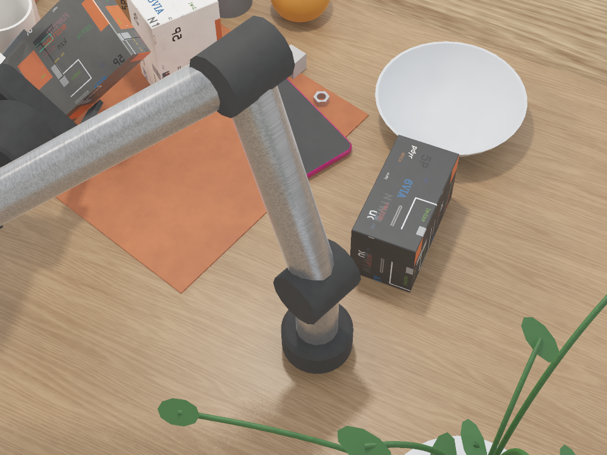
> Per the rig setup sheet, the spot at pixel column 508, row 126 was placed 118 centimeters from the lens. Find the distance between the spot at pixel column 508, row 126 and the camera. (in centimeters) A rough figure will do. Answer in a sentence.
The spot at pixel column 508, row 126 is at a depth of 118 centimeters.
